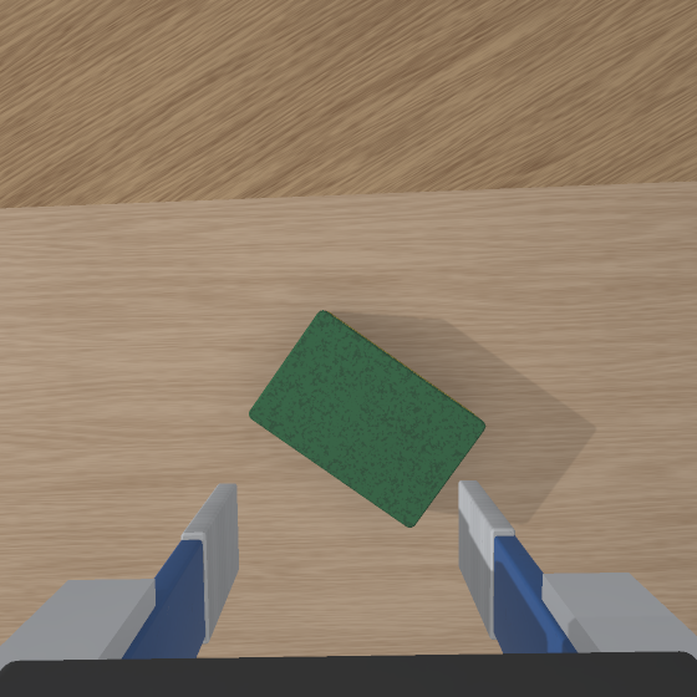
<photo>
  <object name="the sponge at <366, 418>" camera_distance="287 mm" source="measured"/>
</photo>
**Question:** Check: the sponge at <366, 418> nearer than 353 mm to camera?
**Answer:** Yes

